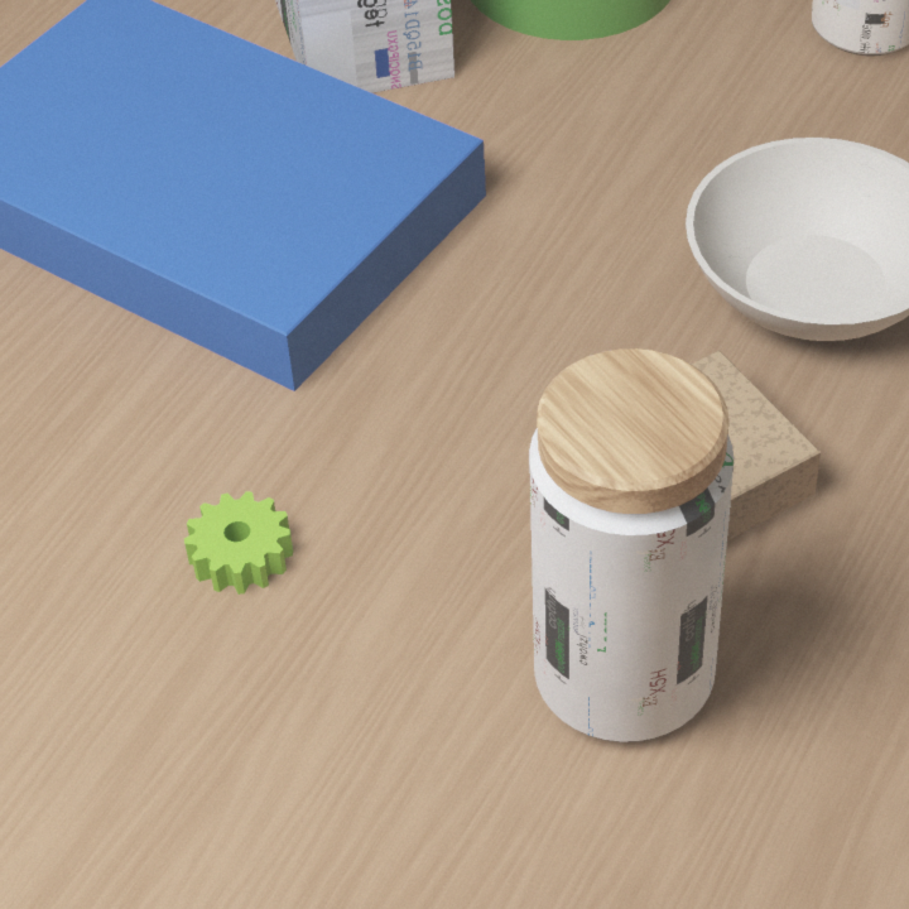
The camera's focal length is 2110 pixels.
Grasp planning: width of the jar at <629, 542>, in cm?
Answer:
approx. 6.3 cm
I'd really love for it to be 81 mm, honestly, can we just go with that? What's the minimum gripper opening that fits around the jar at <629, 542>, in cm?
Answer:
approx. 6.3 cm
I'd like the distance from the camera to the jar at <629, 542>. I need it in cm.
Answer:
approx. 65.3 cm
